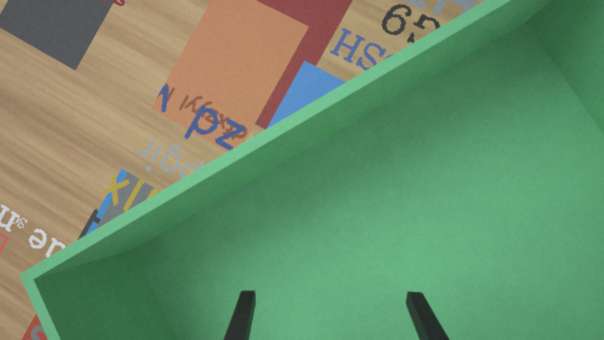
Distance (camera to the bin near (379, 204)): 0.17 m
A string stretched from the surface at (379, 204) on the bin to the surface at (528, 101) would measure 0.1 m.
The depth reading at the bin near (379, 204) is 0.17 m.
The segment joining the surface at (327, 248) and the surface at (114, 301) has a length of 0.11 m.
